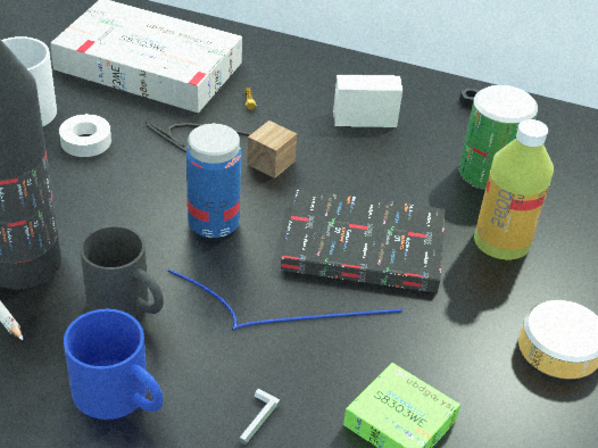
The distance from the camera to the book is 1143 mm.
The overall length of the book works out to 175 mm.
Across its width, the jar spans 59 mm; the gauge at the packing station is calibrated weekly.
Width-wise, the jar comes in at 59 mm.
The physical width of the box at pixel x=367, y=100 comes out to 84 mm.
